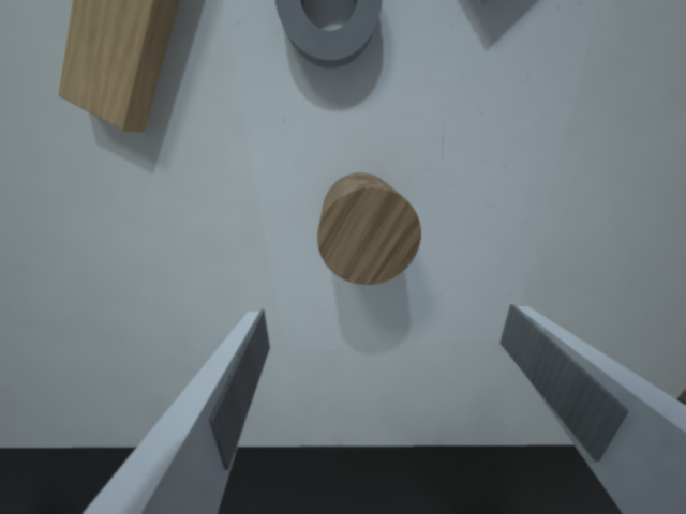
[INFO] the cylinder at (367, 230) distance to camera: 15.1 cm.
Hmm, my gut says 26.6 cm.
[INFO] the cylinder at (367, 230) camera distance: 15.1 cm.
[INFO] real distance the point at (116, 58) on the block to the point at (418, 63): 18.4 cm.
